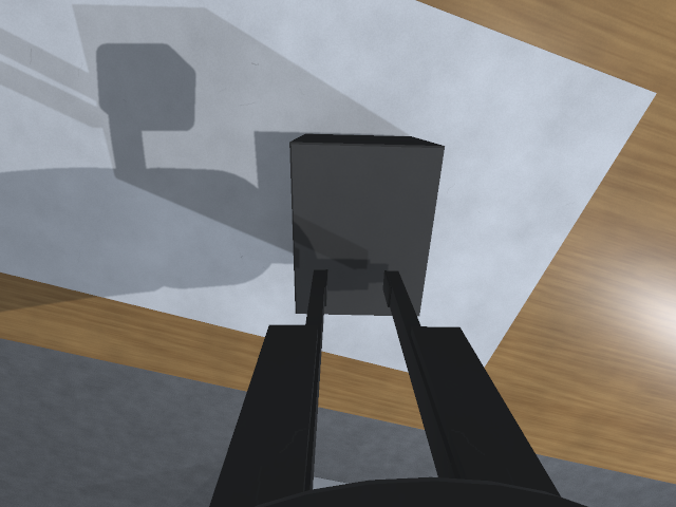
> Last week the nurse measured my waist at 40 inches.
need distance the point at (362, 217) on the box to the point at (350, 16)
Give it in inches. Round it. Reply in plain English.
The vector from the point at (362, 217) on the box to the point at (350, 16) has a length of 4 inches.
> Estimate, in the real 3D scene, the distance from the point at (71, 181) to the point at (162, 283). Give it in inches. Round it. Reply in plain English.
The point at (71, 181) and the point at (162, 283) are 3 inches apart.
